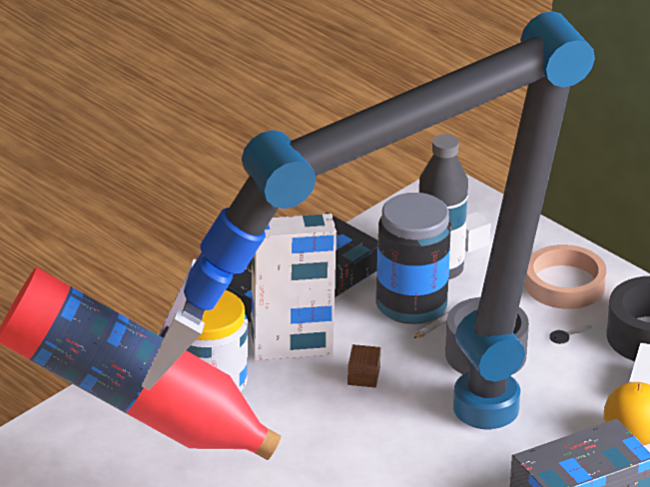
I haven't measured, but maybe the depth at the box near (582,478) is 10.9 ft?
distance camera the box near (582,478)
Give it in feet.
12
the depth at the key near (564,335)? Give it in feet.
13
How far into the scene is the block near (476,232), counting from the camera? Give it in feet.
13.4
